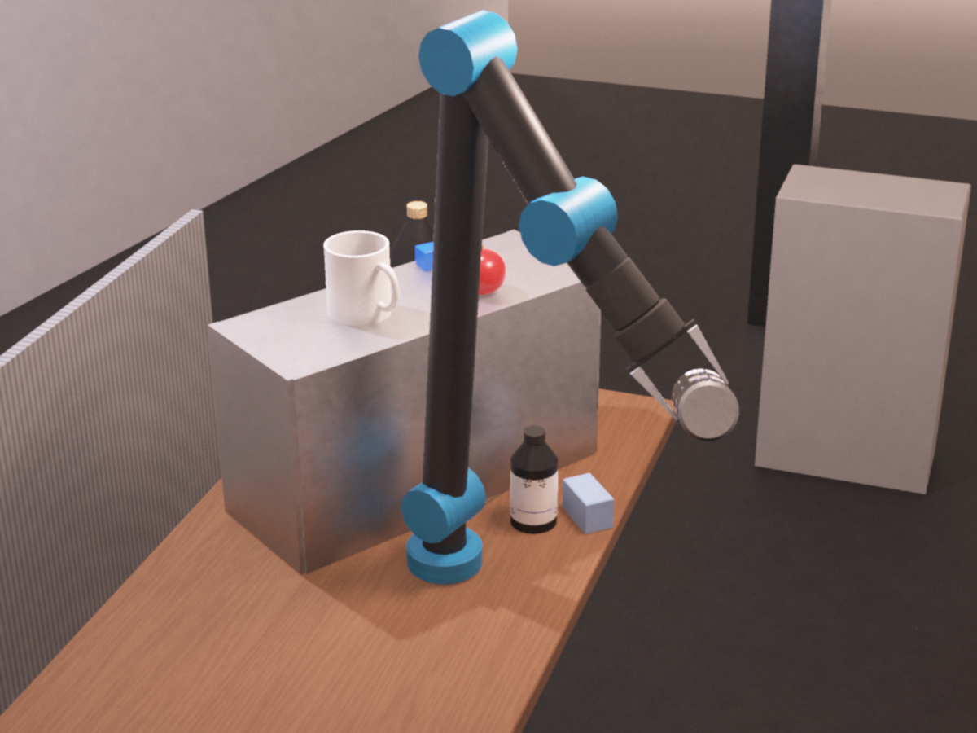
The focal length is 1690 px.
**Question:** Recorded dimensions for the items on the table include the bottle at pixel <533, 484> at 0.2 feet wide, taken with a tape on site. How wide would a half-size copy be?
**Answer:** 0.1 feet.

